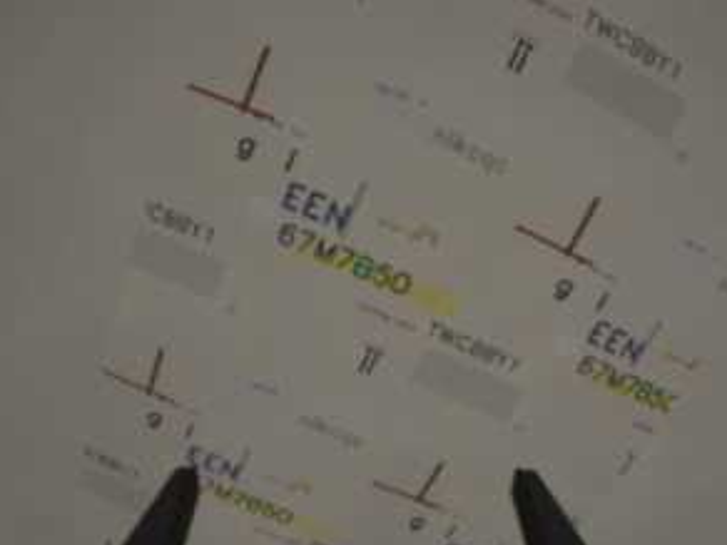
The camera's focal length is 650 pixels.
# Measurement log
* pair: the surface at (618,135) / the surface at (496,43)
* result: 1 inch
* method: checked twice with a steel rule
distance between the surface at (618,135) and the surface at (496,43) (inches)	1
